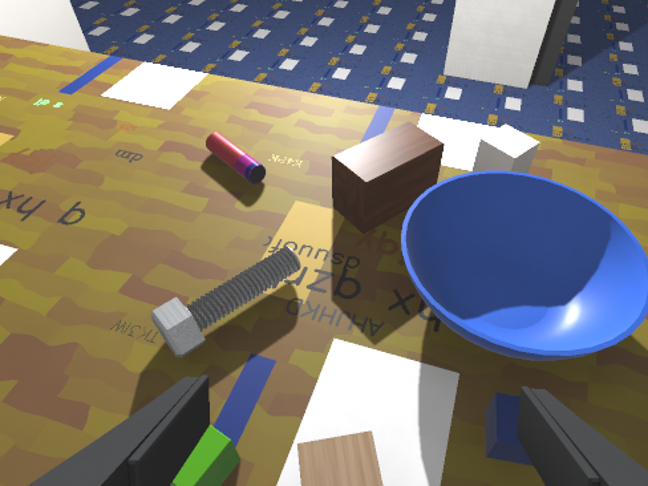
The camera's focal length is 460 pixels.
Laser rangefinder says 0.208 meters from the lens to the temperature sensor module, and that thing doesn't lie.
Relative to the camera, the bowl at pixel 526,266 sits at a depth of 0.327 meters.
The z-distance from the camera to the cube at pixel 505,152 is 0.371 meters.
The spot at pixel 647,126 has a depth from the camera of 1.606 meters.
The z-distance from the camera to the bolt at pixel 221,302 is 0.292 meters.
